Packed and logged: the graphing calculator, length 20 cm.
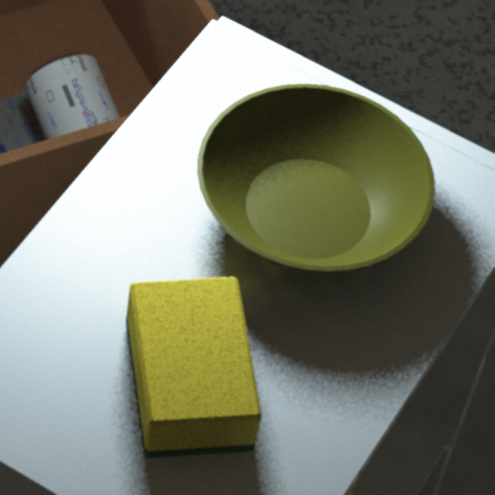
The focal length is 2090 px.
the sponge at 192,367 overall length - 9.2 cm
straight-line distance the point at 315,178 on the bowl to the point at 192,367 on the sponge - 17.2 cm
